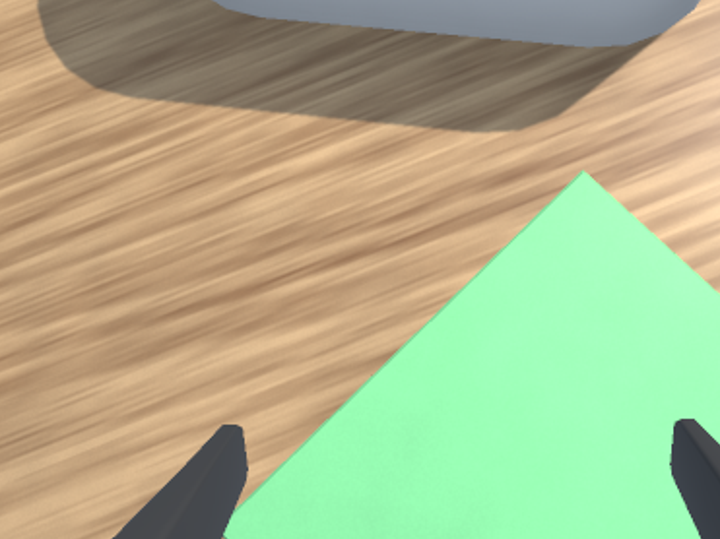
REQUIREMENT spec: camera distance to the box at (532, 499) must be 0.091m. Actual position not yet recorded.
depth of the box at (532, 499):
0.165m
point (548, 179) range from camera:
0.252m
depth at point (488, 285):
0.179m
